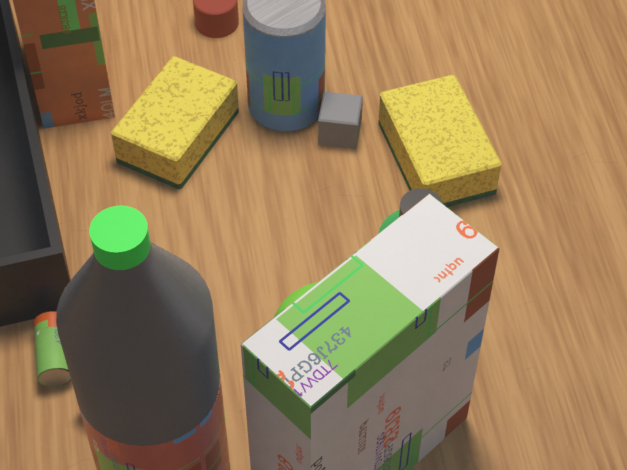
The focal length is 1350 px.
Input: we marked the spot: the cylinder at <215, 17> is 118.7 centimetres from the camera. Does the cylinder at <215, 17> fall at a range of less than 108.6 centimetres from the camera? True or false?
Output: False
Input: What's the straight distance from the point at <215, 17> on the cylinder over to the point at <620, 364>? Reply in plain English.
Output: As the crow flies, the point at <215, 17> on the cylinder to the point at <620, 364> is 46.3 centimetres.
